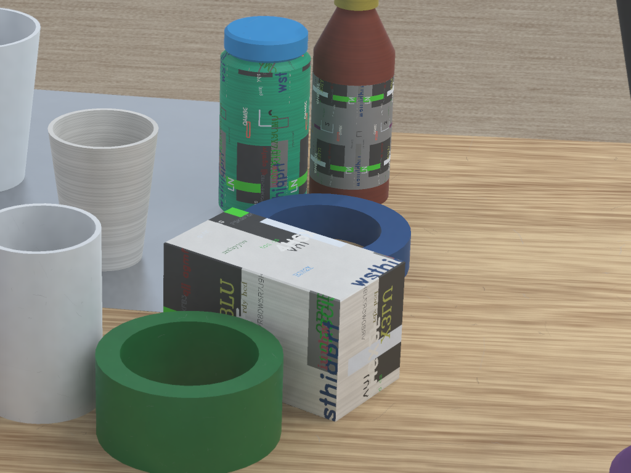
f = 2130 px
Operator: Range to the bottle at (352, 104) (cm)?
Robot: approximately 143.6 cm
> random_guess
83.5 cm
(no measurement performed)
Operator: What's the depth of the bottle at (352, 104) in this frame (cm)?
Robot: approximately 143.6 cm
